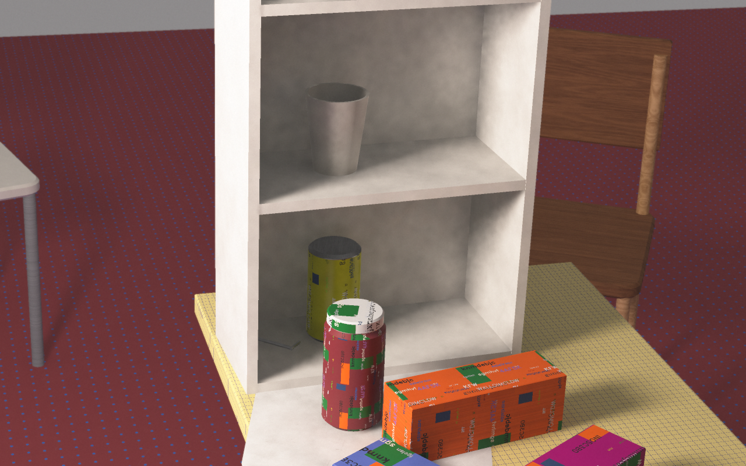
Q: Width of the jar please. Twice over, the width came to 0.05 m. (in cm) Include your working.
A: Real size ≈ 5.0 cm (as stated)
There's nothing to calculate: the width is 5.0 cm.
